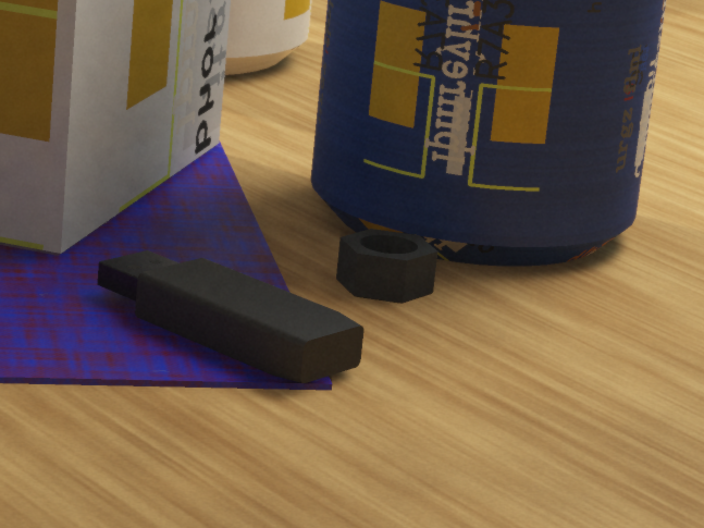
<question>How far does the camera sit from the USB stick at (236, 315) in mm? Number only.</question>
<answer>406</answer>
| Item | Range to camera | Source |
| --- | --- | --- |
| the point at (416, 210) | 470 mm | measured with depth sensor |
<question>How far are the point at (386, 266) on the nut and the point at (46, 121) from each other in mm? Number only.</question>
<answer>68</answer>
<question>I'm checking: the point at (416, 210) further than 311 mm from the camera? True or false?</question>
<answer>True.</answer>
